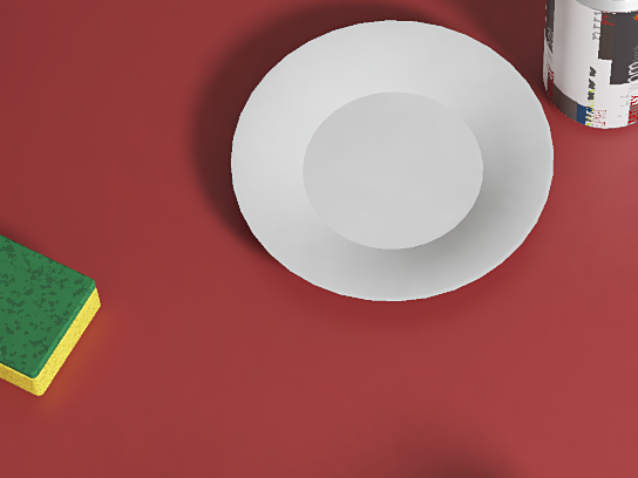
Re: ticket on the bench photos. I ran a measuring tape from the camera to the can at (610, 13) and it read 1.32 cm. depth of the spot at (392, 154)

Roughly 1.41 m from the viewpoint.

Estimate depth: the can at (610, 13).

I think there's been a mix-up: it looks like 1.32 m, not 1.32 cm.

